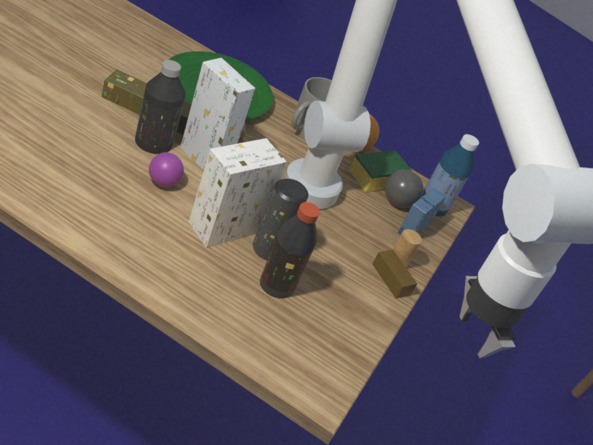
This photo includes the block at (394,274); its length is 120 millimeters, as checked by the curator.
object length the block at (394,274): 120 millimeters
